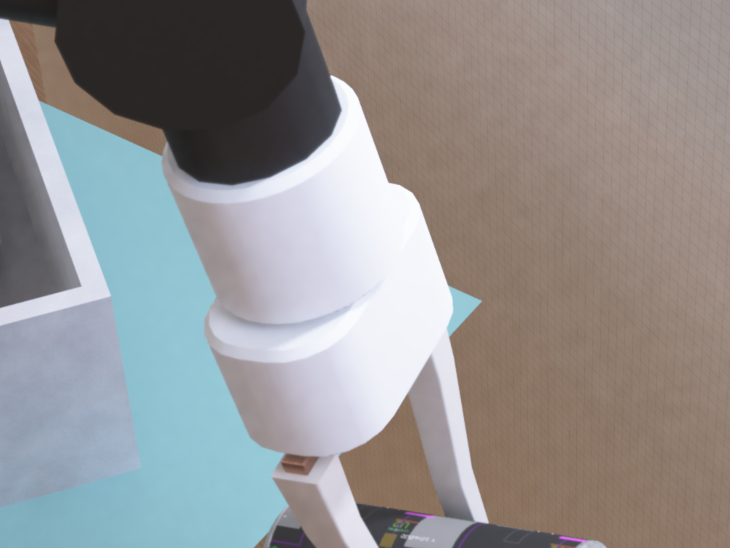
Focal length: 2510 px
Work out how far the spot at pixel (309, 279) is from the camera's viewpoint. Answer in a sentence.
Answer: In camera coordinates, the spot at pixel (309, 279) has a depth of 82.4 centimetres.
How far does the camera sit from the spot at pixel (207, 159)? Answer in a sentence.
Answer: The spot at pixel (207, 159) is at a depth of 80.2 centimetres.
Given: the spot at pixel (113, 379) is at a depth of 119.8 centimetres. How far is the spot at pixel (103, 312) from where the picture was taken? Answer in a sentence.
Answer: The scene depth at the spot at pixel (103, 312) is 116.7 centimetres.
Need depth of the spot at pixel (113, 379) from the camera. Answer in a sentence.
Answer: Relative to the camera, the spot at pixel (113, 379) sits at a depth of 119.8 centimetres.
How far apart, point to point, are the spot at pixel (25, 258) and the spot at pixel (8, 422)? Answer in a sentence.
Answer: Going straight from the spot at pixel (25, 258) to the spot at pixel (8, 422) covers 17.8 centimetres.
